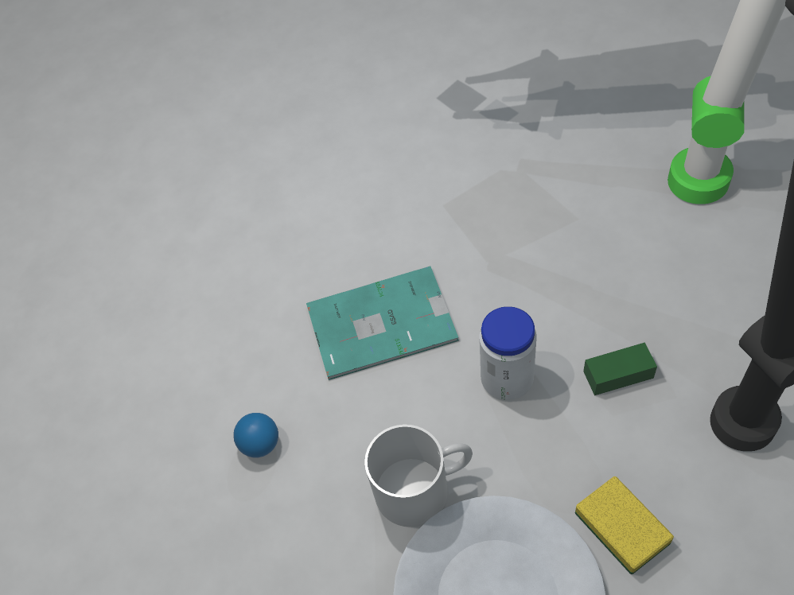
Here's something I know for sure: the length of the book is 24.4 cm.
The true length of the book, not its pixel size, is 24.4 cm.
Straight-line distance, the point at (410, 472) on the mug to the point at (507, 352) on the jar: 26.5 cm.
